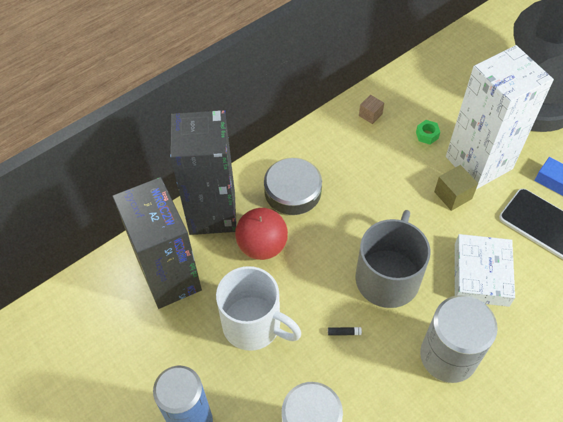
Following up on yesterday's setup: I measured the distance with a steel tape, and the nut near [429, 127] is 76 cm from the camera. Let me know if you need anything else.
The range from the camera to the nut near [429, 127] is 76 cm.
